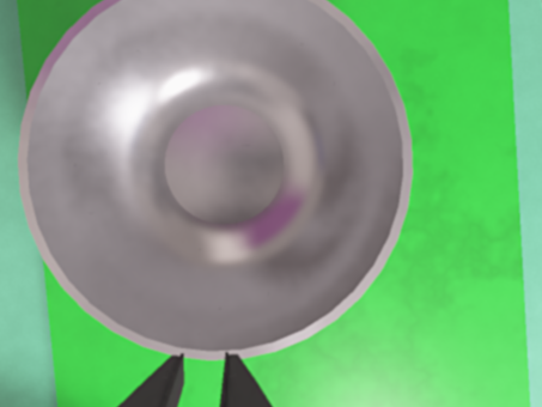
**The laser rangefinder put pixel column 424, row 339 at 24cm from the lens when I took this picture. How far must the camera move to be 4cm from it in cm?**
That comes to 20cm.

